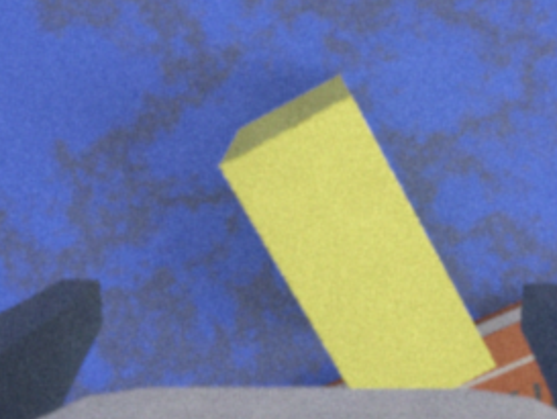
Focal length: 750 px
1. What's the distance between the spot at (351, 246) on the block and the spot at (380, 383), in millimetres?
43 millimeters
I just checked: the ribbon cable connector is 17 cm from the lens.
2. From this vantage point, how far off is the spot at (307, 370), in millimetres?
295 millimeters
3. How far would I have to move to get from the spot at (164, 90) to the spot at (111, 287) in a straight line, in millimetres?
77 millimeters
